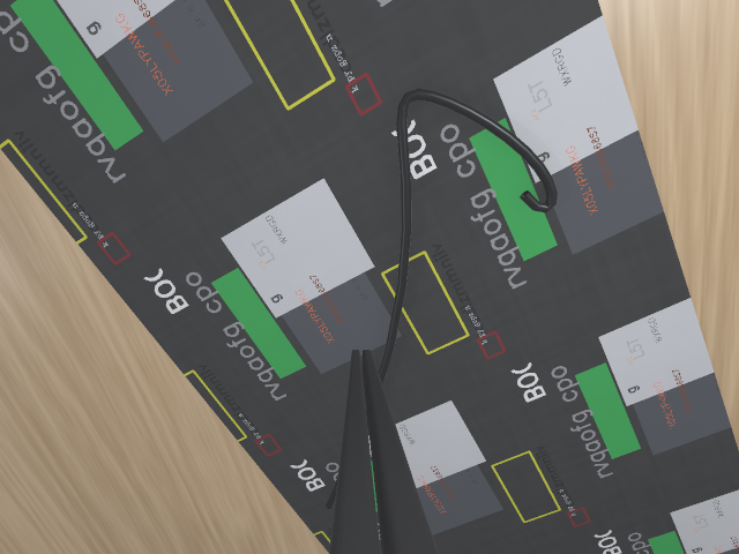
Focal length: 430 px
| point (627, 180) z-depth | 23 centimetres. |
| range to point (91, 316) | 24 centimetres. |
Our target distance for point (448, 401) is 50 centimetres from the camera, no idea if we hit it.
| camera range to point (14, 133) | 20 centimetres. |
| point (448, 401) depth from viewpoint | 27 centimetres. |
